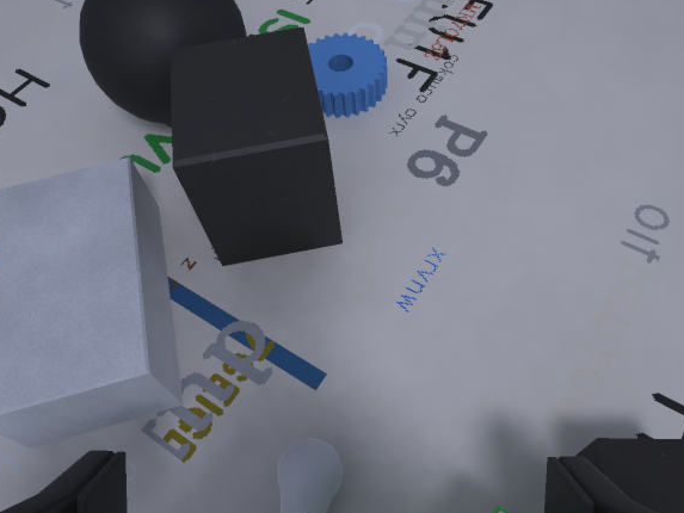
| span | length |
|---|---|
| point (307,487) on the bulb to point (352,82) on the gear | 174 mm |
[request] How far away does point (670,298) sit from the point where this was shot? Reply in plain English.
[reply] Depth: 207 mm.
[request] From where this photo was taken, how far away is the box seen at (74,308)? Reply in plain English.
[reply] The camera is 185 mm from the box seen at (74,308).
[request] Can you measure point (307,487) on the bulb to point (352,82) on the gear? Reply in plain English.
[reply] It comes to 174 mm.
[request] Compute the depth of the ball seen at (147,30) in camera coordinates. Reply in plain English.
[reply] 216 mm from the camera.
